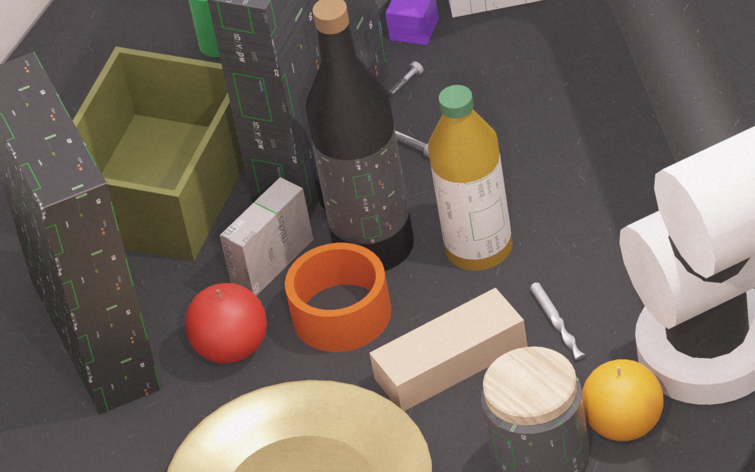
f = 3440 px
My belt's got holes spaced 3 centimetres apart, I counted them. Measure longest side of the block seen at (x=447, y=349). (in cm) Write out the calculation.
Distance from the camera ≈ 309.8 cm
Edges: (380, 385), (518, 313)
Size in the image = √((518 − 380)² + (385 − 313)²) = 156 px
True size = distance from the camera × size in the image ÷ focal length = 309.8 × 156 ÷ 3440 = 14.0 cm
